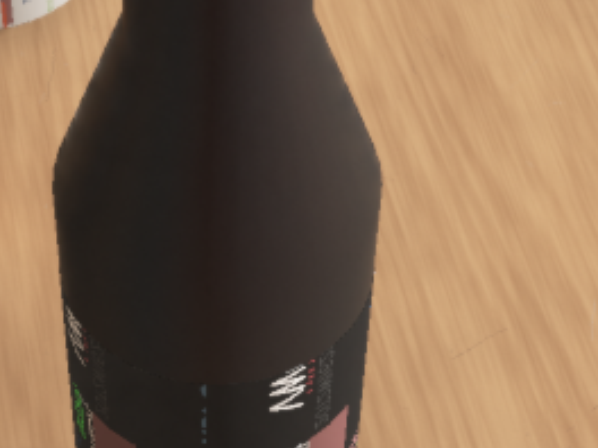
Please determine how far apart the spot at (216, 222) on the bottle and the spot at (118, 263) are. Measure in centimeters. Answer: Straight line: 2.1 cm.
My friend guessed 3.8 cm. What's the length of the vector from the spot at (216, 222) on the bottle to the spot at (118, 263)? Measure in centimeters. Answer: Estimated: 2.1 cm.
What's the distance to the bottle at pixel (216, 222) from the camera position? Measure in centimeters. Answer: It's about 33.5 cm away.
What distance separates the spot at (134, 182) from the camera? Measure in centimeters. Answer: It's about 33.5 cm away.
